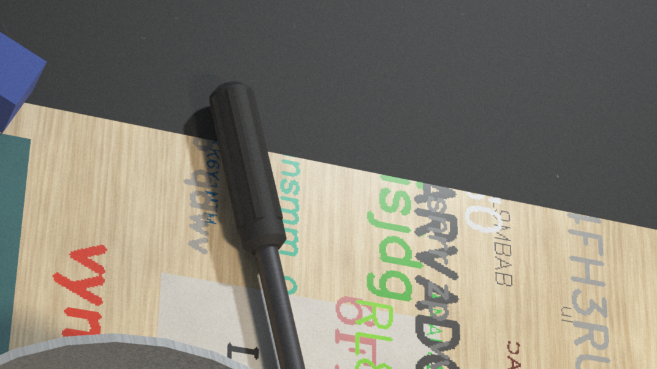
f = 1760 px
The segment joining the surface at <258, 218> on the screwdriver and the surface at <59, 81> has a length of 96 mm.
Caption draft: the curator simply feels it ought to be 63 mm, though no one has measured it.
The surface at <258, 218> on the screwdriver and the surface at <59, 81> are 96 mm apart.
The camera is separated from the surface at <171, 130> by 700 mm.
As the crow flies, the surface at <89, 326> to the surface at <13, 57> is 105 mm.
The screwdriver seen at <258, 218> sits 676 mm from the camera.
